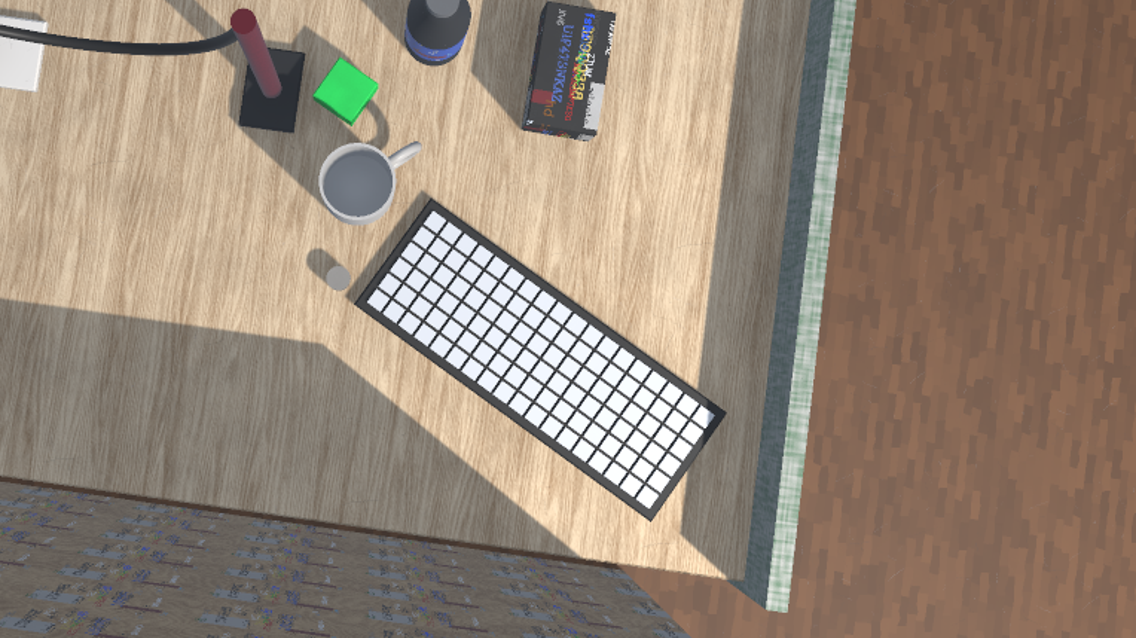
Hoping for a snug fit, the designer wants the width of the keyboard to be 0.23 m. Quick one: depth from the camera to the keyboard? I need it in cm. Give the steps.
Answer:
Real size ≈ 12.8 cm
Opposite edges: (502, 412), (579, 306)
Size in pixels = √((579 - 502)² + (412 - 306)²) = 131 px
Focal length ≈ 1880 px
Distance from the camera = focal length · real size / size in pixels = 1880 · 12.8 / 131 = 183.7 cm
